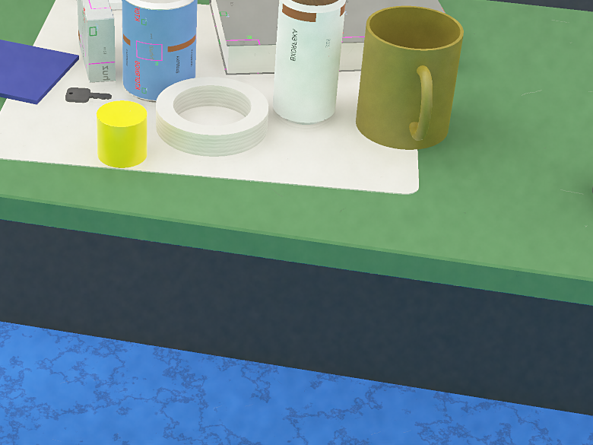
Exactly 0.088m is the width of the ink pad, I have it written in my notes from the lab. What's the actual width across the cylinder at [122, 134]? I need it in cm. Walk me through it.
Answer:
Depth ~ 113.4 cm
Edge pixels: (96, 134), (147, 134)
Apparent size = 147 - 96 = 51 px
Focal length ~ 1240 px
Actual size = depth * apparent size / focal length = 113.4 * 51 / 1240 = 4.7 cm
